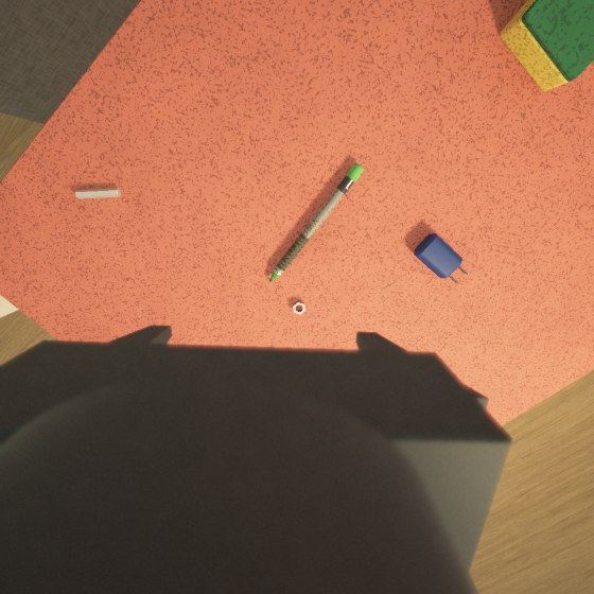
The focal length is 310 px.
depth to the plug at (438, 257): 31 centimetres
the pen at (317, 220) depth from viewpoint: 30 centimetres
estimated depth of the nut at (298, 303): 34 centimetres
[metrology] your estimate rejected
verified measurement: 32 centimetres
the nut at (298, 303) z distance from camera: 32 centimetres
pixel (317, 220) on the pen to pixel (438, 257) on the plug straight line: 12 centimetres
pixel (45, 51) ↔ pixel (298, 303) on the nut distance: 64 centimetres
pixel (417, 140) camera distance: 28 centimetres
